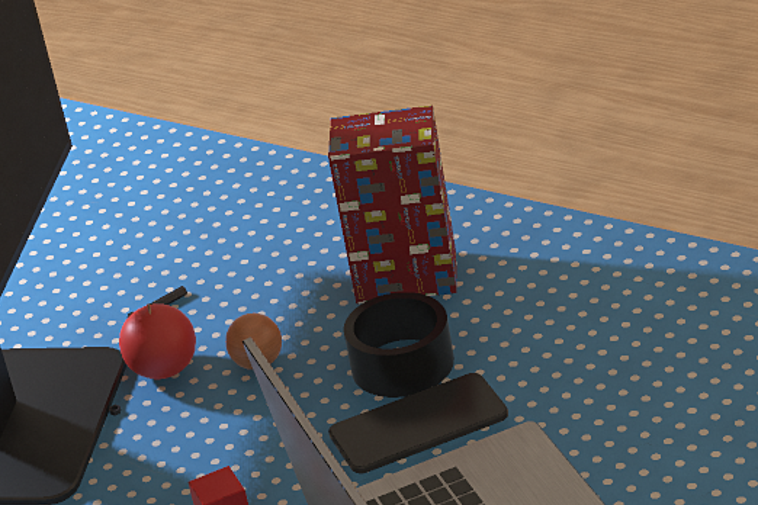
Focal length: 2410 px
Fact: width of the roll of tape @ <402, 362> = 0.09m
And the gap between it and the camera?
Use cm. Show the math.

True size ≈ 9.0 cm (from the question)
Edges: (349, 354), (449, 335)
Apparent size = √((449 − 349)² + (354 − 335)²) = 102 px
Depth = focal length × true size / apparent size = 2410 × 9.0 / 102 = 212.6 cm
